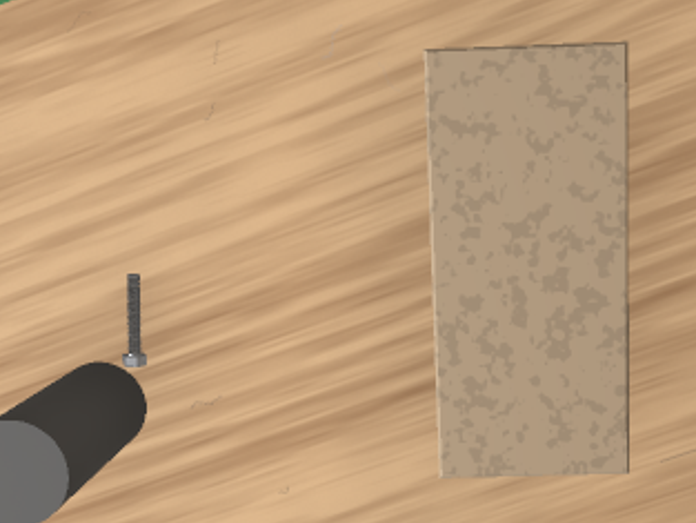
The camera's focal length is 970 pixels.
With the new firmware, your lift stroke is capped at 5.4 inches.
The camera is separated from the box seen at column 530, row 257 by 9.6 inches.
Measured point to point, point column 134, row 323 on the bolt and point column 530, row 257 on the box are 4.9 inches apart.
